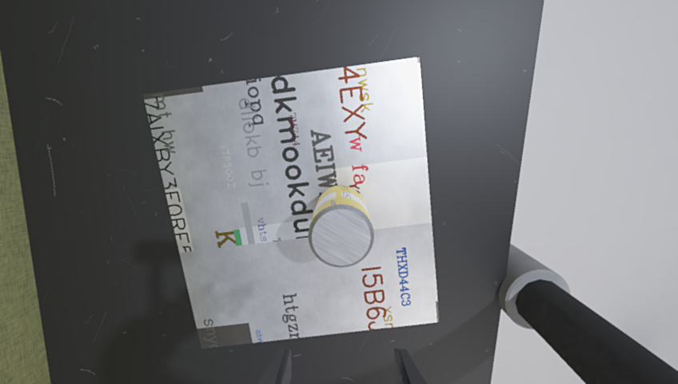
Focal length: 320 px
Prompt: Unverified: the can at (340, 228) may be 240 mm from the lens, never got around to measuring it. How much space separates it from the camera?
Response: About 310 mm from the camera.

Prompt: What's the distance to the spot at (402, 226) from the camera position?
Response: It's 436 mm away.

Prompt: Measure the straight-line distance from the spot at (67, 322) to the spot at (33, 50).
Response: The distance is about 375 mm.

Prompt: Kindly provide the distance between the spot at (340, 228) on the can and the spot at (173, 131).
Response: Approximately 267 mm.

